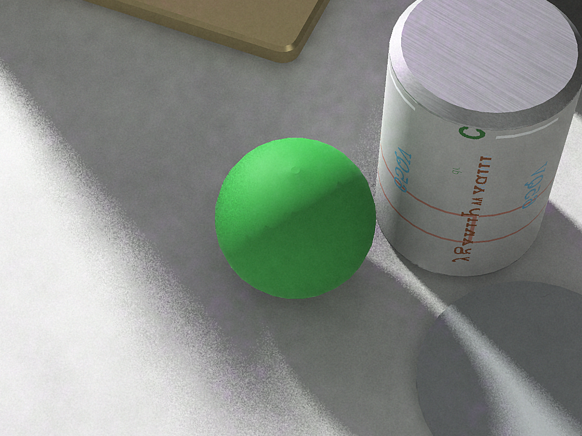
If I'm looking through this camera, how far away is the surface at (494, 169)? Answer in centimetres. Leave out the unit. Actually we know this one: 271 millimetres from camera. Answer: 27.1
